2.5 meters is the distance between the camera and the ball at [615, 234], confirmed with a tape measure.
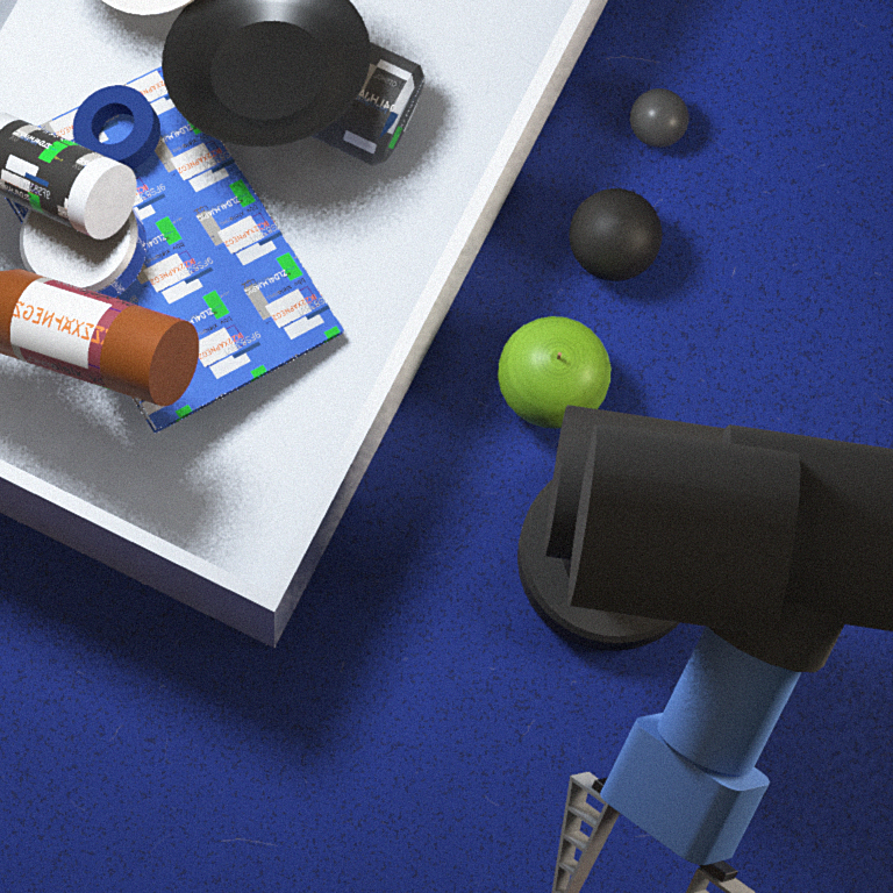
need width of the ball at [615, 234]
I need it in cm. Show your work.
Distance from the camera = 250.0 cm (your figure)
Edges: (574, 214), (656, 255)
Size in pixels = √((656 − 574)² + (255 − 214)²) = 92 px
Focal length ≈ 3450 px
Actual size = distance from the camera × size in pixels ÷ focal length = 250.0 × 92 ÷ 3450 = 6.7 cm
